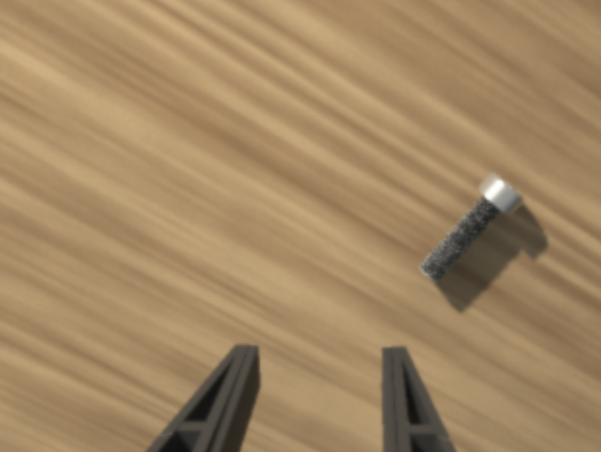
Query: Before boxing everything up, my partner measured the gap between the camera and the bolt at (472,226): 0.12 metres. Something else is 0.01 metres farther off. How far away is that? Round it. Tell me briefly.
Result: That comes to 0.13 metres.
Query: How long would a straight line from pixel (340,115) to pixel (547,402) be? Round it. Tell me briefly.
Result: Measured point to point, pixel (340,115) and pixel (547,402) are 0.1 metres apart.
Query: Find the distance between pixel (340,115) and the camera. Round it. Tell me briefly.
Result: The range from the camera to pixel (340,115) is 0.12 metres.
